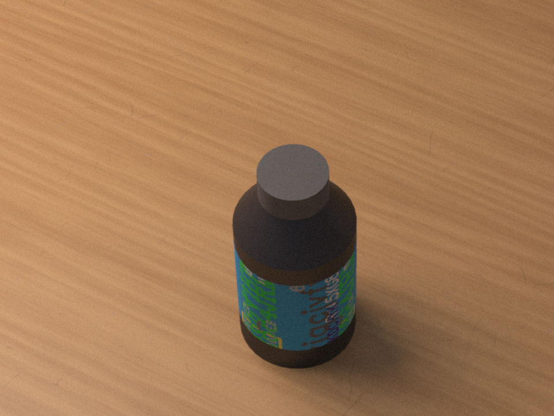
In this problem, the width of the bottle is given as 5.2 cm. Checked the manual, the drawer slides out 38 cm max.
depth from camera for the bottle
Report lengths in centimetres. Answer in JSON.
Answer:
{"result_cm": 76.9}
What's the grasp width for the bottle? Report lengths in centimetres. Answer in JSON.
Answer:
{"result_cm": 5.2}
